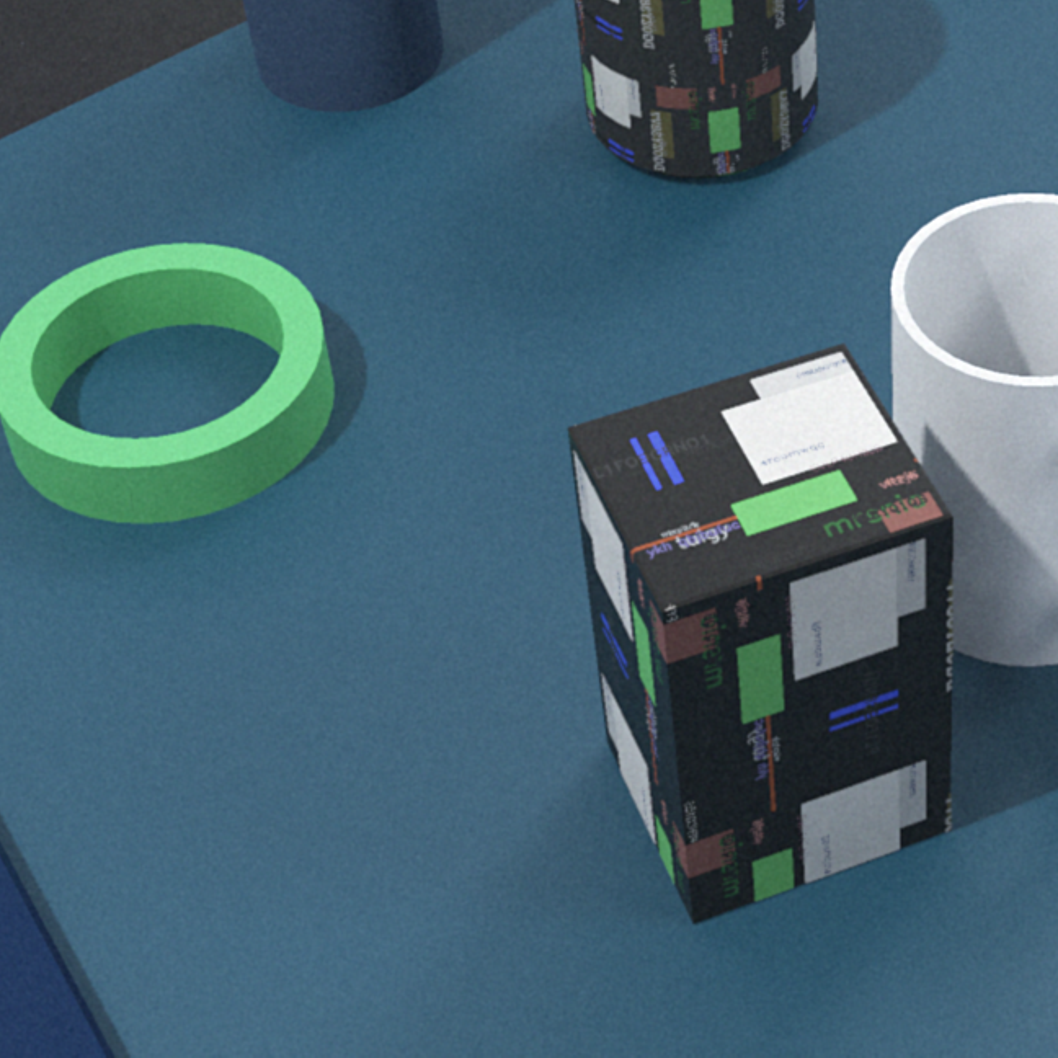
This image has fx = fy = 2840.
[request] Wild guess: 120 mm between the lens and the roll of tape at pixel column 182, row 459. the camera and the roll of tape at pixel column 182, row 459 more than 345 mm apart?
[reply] yes
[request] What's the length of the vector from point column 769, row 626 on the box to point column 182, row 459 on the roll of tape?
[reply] 242 mm
